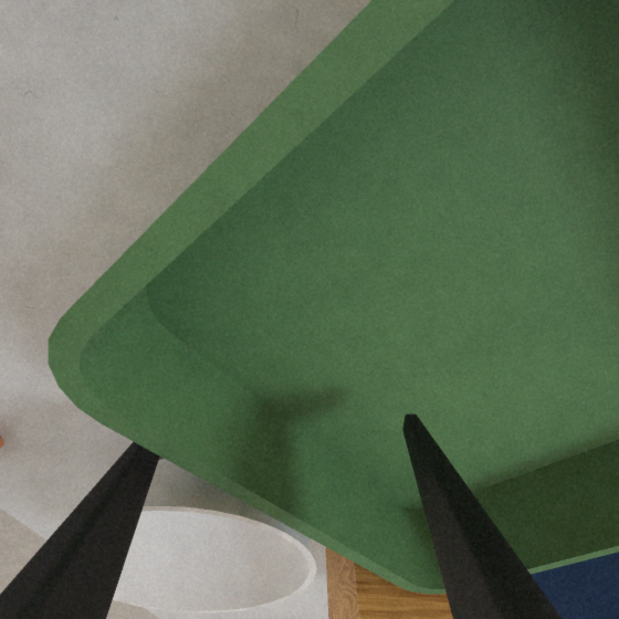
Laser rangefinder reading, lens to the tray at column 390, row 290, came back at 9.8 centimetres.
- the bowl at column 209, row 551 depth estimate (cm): 16.9
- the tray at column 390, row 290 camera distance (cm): 9.8
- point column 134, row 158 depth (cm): 8
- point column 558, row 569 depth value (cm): 18.4
